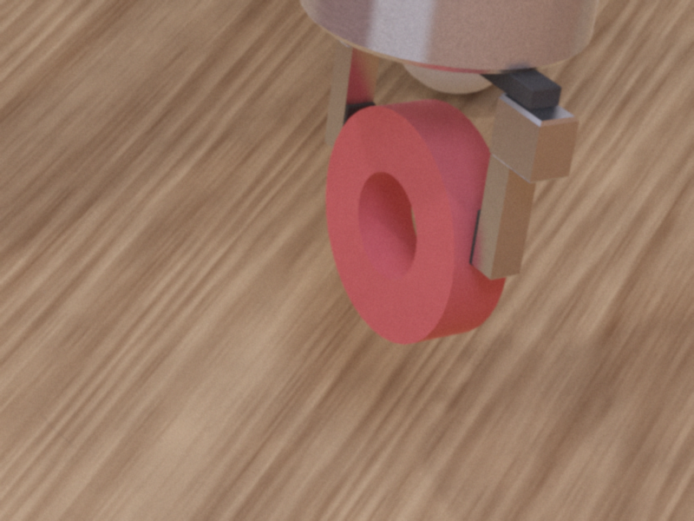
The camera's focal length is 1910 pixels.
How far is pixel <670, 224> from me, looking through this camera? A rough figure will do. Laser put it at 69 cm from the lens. According to the information above, 69 cm.
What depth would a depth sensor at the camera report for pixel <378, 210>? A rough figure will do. It's 54 cm away.
